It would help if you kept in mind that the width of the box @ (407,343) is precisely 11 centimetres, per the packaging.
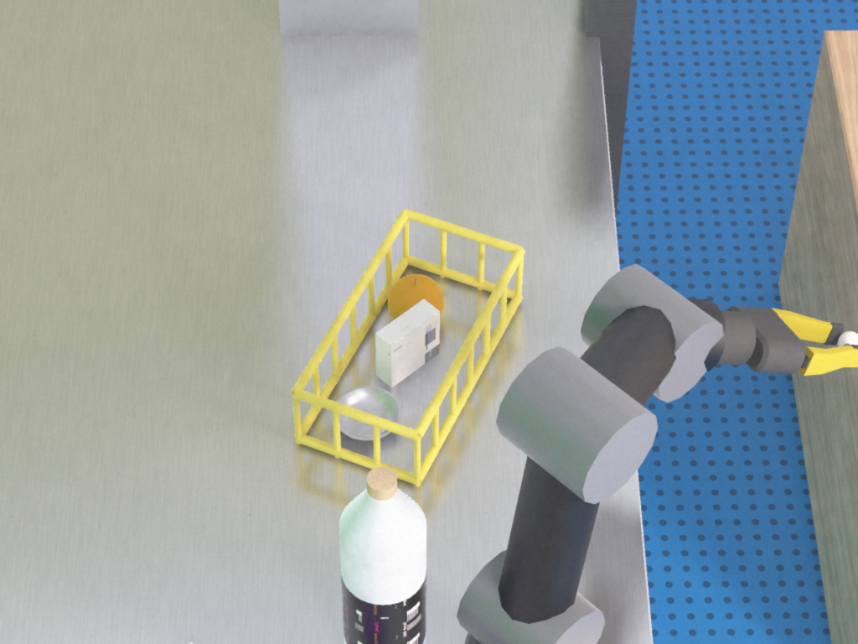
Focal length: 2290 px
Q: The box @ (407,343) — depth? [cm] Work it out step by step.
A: Actual span ≈ 11.0 cm (your figure)
Opposite edges: (376, 365), (439, 319)
Apparent span = √((439 - 376)² + (365 - 319)²) = 78 px
Distance = focal length · actual span / apparent span = 2290 · 11.0 / 78 = 322.9 cm
